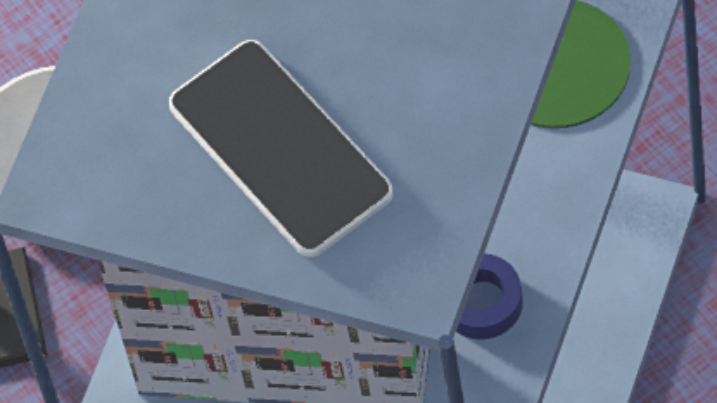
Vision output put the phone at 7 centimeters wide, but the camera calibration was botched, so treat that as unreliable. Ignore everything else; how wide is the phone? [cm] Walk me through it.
Depth ≈ 273.4 cm
Edge pixels: (238, 186), (322, 109)
Span in the image = √((322 − 238)² + (186 − 109)²) = 114 px
Focal length ≈ 4460 px
Actual span = depth × span in the image ÷ focal length = 273.4 × 114 ÷ 4460 = 7.0 cm
